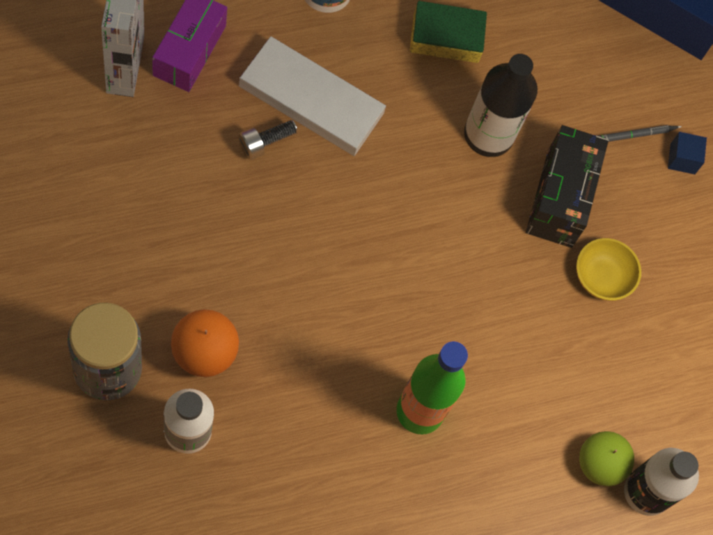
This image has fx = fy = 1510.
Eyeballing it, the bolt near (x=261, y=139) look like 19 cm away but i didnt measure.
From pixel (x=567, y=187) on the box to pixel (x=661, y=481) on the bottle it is 39 cm.
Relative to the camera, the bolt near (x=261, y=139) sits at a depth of 193 cm.
